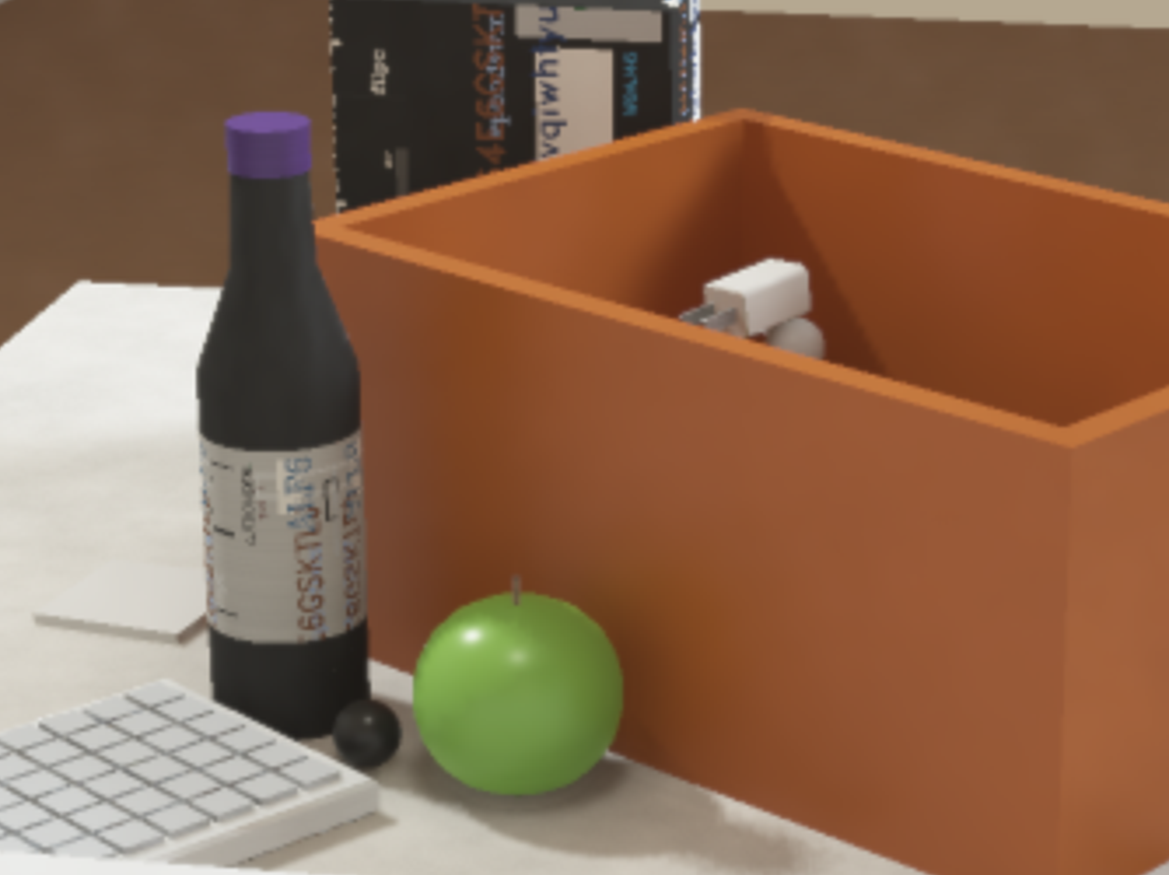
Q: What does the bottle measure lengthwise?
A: Approximately 0.23m
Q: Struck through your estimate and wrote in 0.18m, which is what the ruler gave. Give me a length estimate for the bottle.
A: 0.18m
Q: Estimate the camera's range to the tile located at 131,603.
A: Approximately 1.13m
